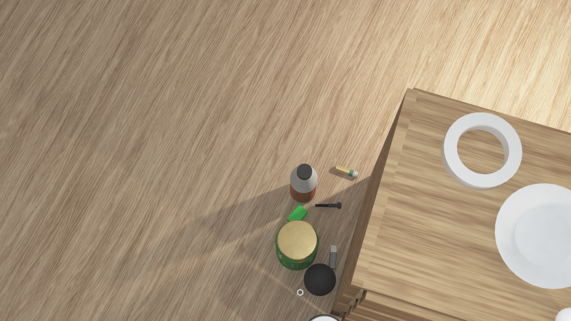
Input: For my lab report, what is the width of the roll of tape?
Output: 11.3 centimetres
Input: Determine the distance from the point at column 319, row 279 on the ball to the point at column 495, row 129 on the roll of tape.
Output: 55.6 centimetres
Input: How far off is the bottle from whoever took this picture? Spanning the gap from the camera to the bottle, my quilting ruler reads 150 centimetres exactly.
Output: 150 centimetres
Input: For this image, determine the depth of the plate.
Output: 108.5 centimetres
